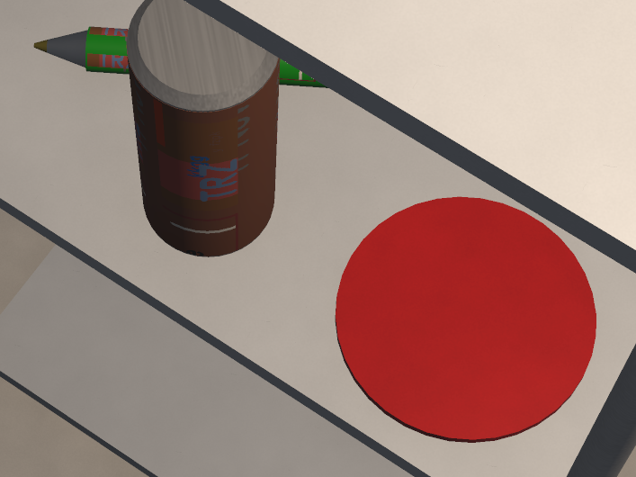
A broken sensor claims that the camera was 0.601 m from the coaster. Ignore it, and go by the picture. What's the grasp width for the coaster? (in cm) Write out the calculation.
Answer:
Distance from the camera ≈ 77.8 cm
Edges: (338, 289), (592, 349)
Apparent size = √((592 - 338)² + (349 - 289)²) = 261 px
Focal length ≈ 1980 px
Physical size = distance from the camera × apparent size / focal length = 77.8 × 261 / 1980 = 10.3 cm
